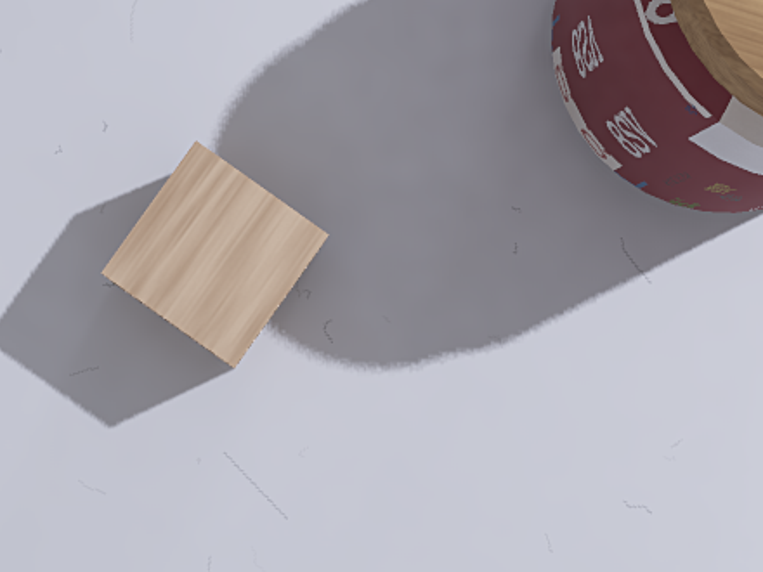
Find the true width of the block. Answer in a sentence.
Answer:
Width-wise, the block comes in at 0.038 m.
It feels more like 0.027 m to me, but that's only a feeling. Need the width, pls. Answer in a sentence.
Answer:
In reality, the block is 0.038 m wide.
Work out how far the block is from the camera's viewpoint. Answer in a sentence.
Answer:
Seen from the camera, the block lies at a depth of 0.395 m.
